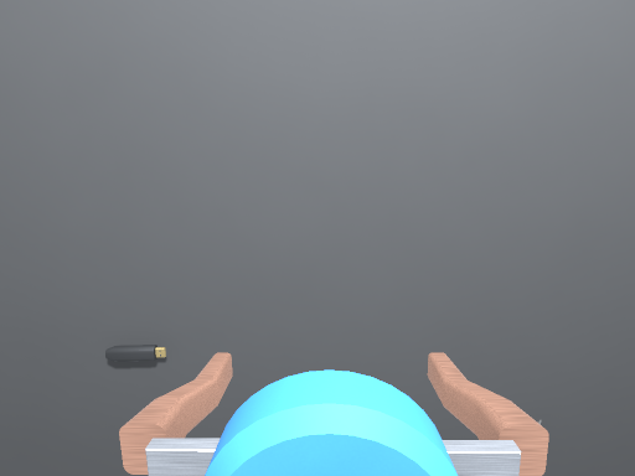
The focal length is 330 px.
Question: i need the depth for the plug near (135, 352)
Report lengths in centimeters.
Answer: 25.3 cm

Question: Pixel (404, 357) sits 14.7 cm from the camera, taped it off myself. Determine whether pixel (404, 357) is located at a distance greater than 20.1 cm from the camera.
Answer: no

